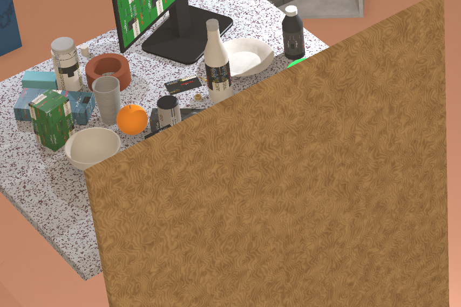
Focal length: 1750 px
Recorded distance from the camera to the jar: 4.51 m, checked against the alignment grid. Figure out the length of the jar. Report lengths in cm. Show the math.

Depth ≈ 451.0 cm (your figure)
Edge pixels: (61, 37), (71, 90)
Span in pixels = √((71 − 61)² + (90 − 37)²) = 54 px
Actual span = depth × span in pixels / focal length = 451.0 × 54 / 1750 = 13.9 cm
